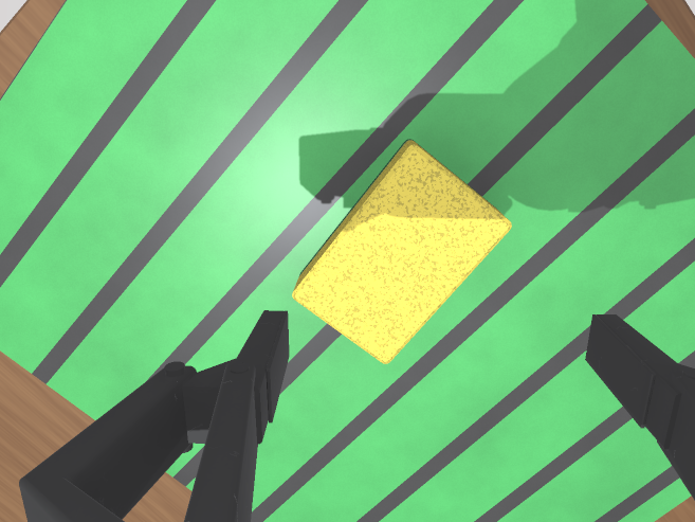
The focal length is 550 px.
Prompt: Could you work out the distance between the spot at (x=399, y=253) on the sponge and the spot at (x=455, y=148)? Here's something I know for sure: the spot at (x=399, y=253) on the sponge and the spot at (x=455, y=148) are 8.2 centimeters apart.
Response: 8.2 centimeters

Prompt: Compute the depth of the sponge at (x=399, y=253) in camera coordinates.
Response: 33.9 centimeters

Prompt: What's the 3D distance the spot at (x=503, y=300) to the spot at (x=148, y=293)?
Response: 25.8 centimeters

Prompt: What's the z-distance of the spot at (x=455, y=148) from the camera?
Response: 36 centimeters

